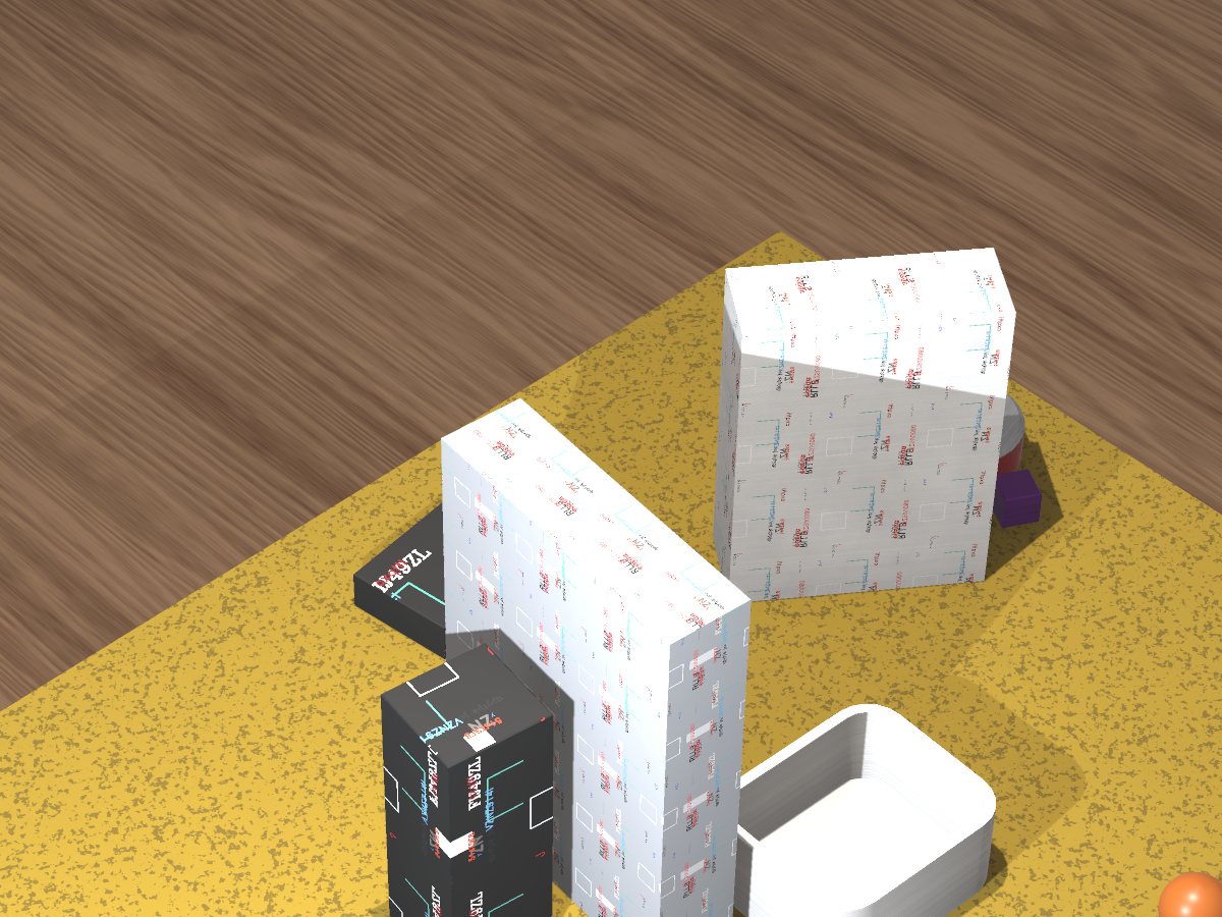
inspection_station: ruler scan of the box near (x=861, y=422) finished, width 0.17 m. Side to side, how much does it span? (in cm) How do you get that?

Actual size = 17.0 cm (your figure)
No estimate is needed, so the answer is 17.0 cm.
